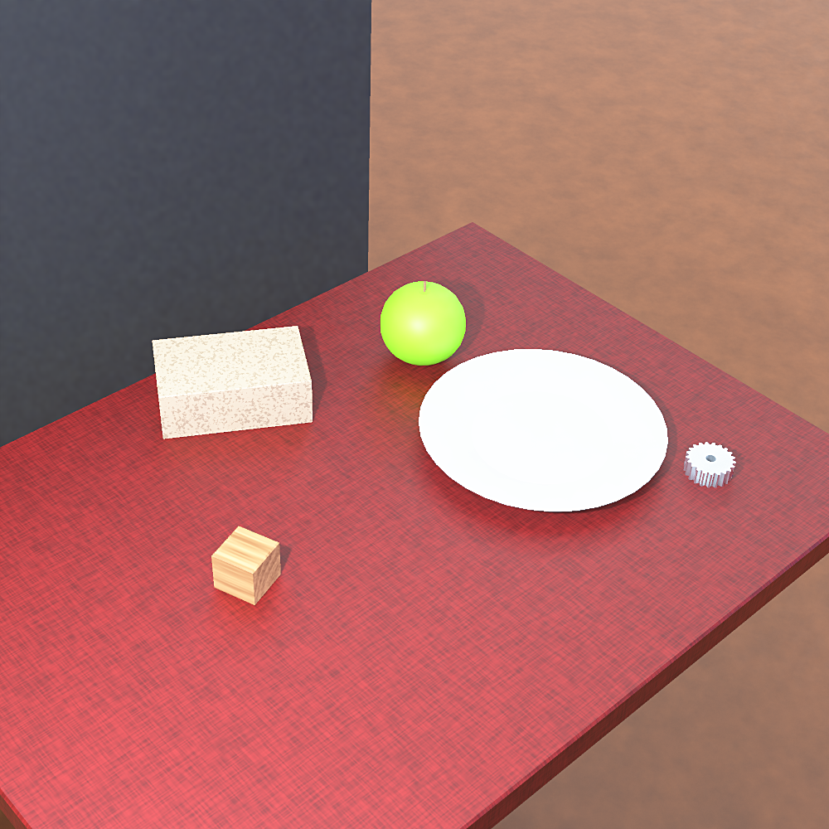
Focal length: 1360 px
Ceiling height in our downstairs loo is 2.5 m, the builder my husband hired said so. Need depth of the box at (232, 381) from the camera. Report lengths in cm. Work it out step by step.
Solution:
Actual span ~ 12.8 cm
Endpoints: (157, 389), (308, 373)
Span in pixels = sqrt((308 - 157)**2 + (389 - 373)**2) = 152 px
Depth = focal length * actual span / span in pixels = 1360 * 12.8 / 152 = 114.5 cm
